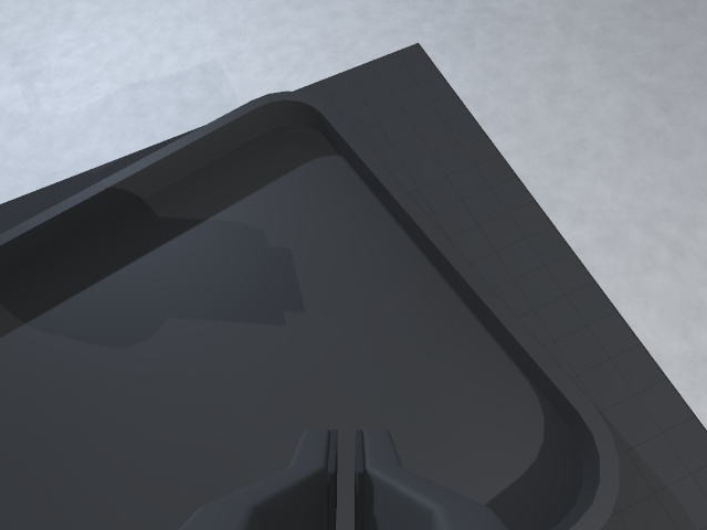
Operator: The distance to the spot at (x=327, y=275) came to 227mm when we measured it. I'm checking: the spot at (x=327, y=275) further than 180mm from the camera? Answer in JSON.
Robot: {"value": true}
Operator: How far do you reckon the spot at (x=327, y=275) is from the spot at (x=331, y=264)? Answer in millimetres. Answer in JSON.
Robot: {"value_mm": 6}
